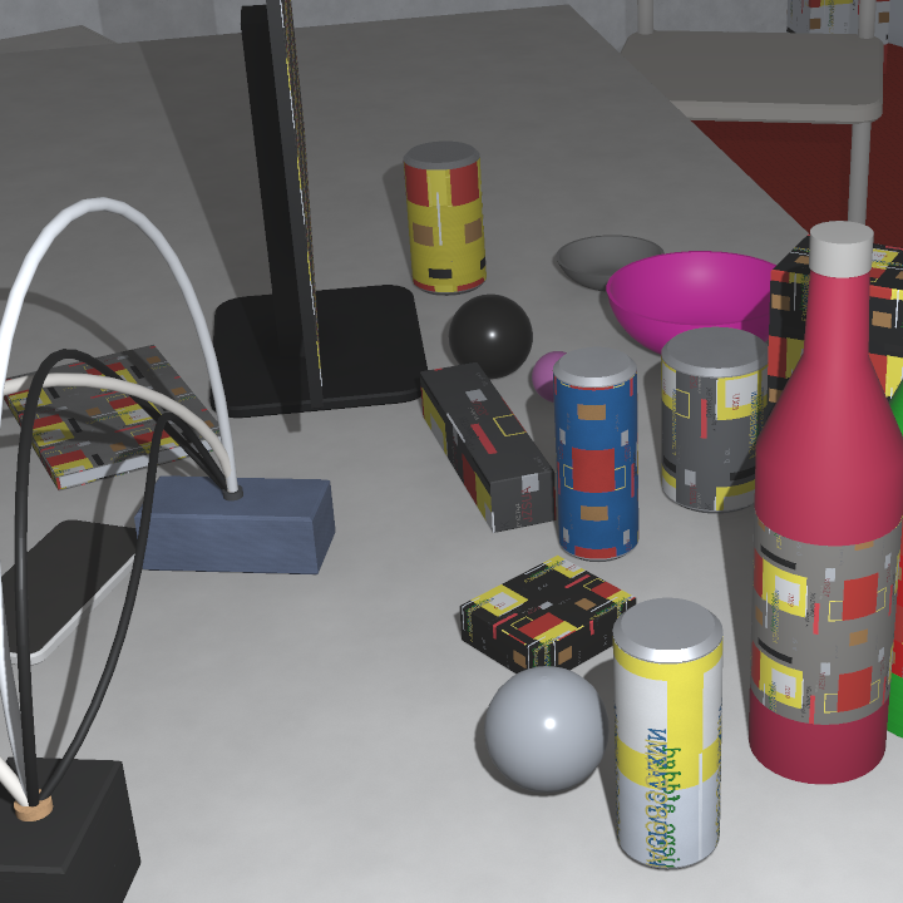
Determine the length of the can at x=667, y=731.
13.9 cm.
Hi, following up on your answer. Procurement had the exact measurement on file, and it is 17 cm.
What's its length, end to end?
17 cm.
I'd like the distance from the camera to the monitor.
179.2 cm.
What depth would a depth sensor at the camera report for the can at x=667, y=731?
101.7 cm.
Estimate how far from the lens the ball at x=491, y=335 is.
163.8 cm.
